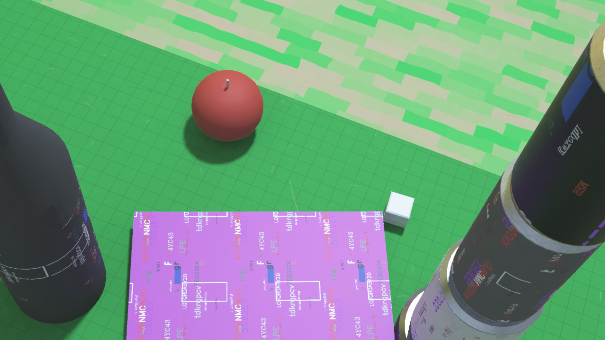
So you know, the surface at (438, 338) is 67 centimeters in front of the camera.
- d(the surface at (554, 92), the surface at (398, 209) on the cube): 130.4 centimeters
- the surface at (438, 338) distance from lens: 67 centimeters
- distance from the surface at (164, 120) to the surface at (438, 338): 36.9 centimeters
